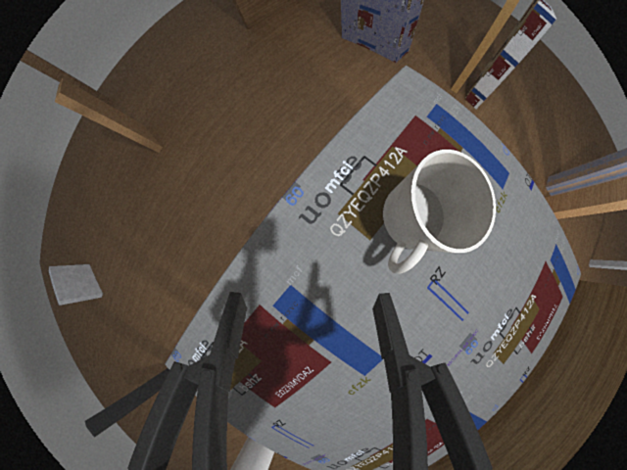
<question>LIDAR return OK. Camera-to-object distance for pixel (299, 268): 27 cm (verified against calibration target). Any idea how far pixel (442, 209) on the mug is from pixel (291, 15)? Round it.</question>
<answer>213 cm</answer>
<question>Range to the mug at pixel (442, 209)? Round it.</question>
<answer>Depth: 25 cm.</answer>
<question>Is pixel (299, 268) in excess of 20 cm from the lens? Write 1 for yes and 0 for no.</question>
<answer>1</answer>
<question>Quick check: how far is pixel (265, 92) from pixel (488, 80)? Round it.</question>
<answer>It comes to 138 cm.</answer>
